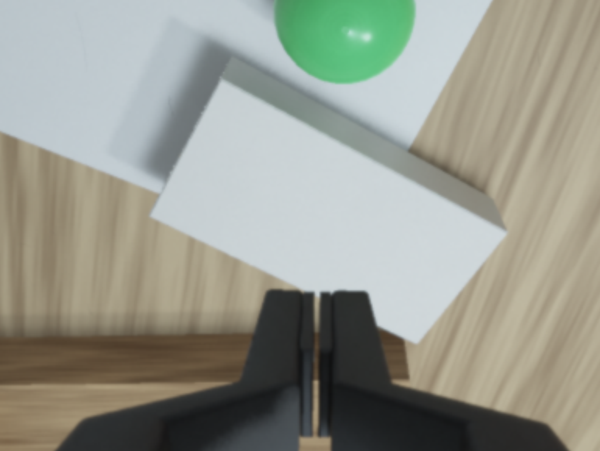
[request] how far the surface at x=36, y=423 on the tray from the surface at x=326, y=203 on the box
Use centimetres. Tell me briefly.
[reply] 24.7 cm or so.
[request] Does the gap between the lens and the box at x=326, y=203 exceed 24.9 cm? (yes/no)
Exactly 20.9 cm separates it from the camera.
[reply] no
